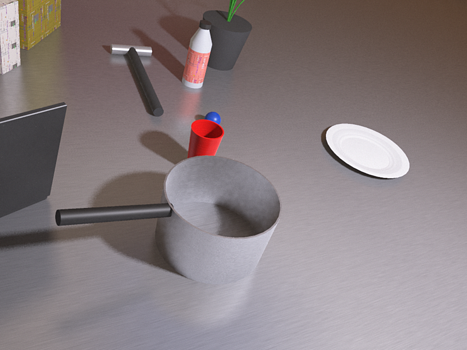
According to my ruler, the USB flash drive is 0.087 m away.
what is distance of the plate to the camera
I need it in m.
Around 1.207 m
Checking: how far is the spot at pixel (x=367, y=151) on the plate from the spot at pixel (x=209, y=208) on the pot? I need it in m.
Around 0.531 m
